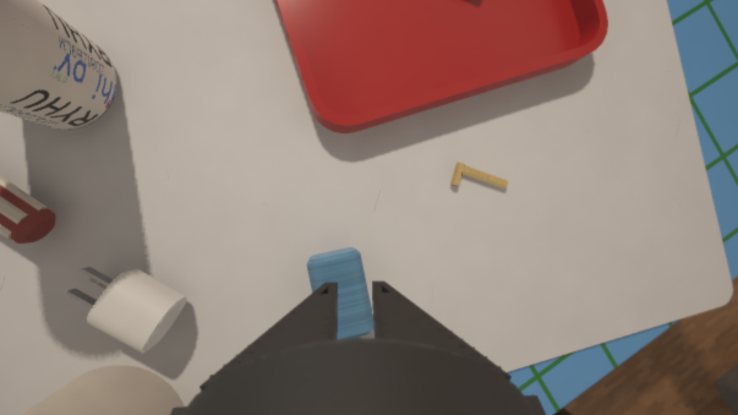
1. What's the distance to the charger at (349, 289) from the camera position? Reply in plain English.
The depth is 18.7 centimeters.
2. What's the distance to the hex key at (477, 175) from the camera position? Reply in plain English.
The camera is 22.1 centimeters from the hex key at (477, 175).
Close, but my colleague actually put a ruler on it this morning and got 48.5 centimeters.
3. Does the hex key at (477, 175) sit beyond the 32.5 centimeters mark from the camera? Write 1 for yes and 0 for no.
1
